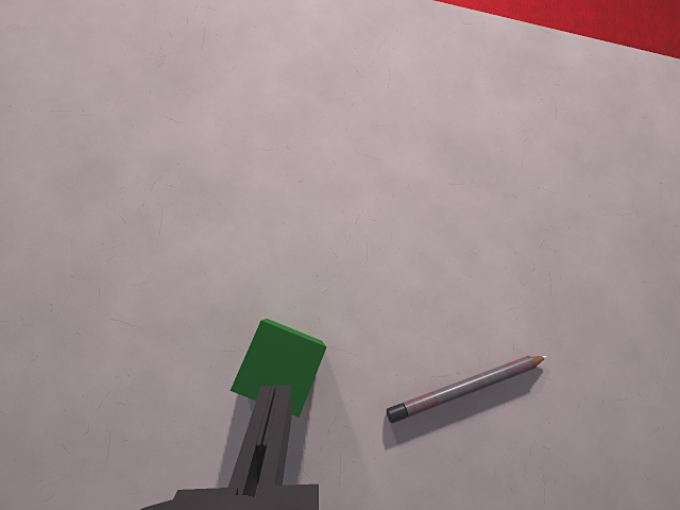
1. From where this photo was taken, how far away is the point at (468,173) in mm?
289
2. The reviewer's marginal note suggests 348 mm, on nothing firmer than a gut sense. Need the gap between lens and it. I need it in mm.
289
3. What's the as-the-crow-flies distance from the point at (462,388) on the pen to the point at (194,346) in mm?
194
